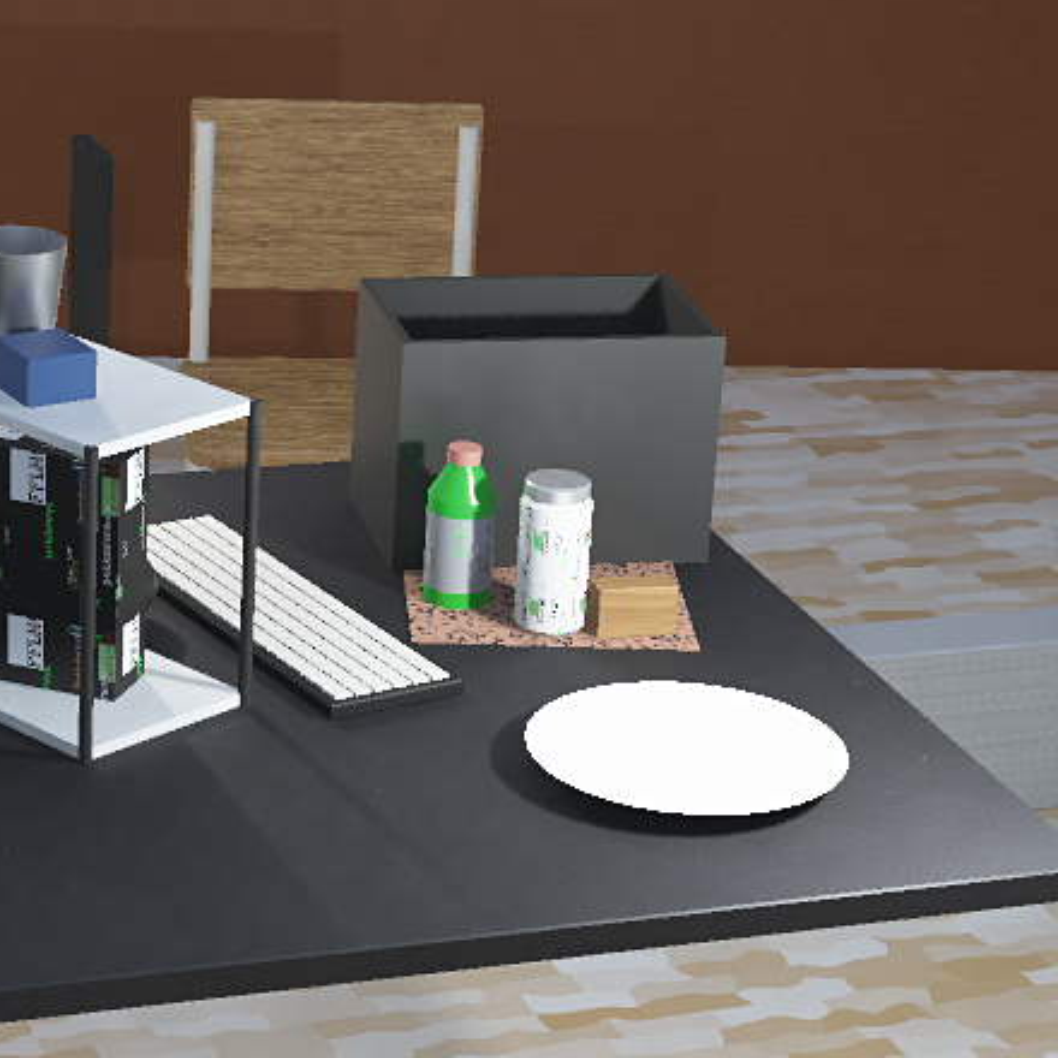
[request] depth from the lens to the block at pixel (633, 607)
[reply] approx. 10.4 feet
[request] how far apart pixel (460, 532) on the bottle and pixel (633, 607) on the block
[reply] approx. 0.5 feet
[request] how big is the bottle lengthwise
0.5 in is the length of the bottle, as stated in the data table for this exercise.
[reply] I think there's been a mix-up: it looks like 0.5 feet, not 0.5 in.
